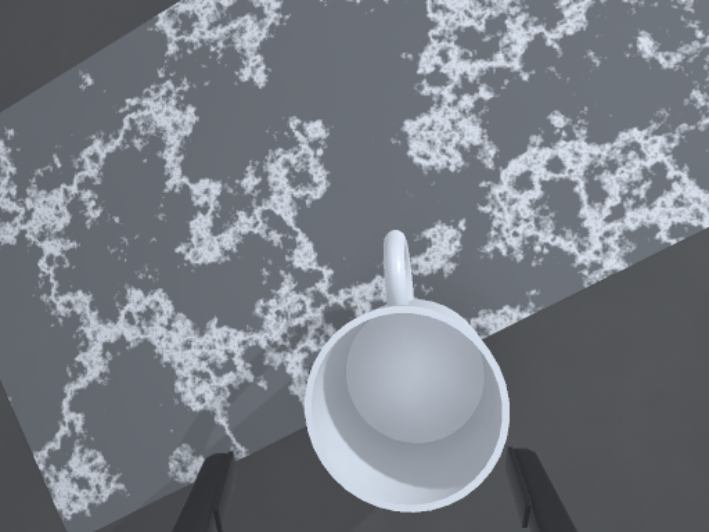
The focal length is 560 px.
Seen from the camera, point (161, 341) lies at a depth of 35.4cm.
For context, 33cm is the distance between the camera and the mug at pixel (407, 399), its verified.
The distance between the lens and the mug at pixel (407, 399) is 33cm.
